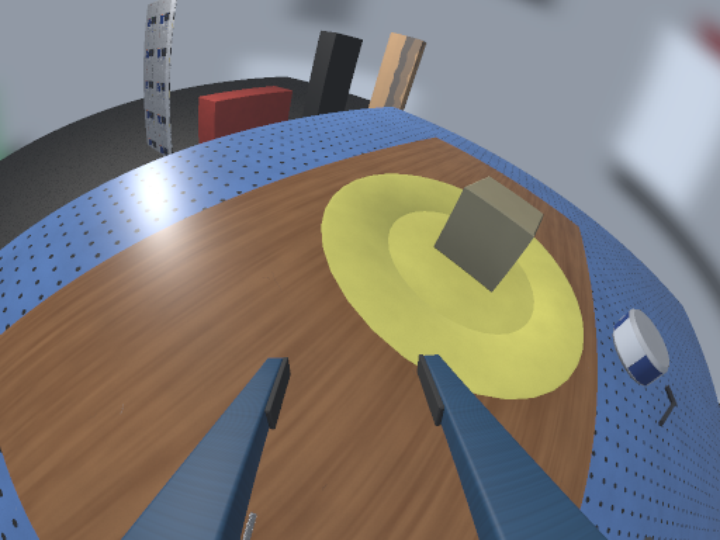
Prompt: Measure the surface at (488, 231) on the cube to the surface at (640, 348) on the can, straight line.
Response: 20.7 cm

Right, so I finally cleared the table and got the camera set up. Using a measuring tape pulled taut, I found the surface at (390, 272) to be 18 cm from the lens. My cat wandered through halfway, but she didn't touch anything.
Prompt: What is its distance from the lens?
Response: 18 cm

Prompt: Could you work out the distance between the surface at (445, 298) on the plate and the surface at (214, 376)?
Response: 14.4 cm

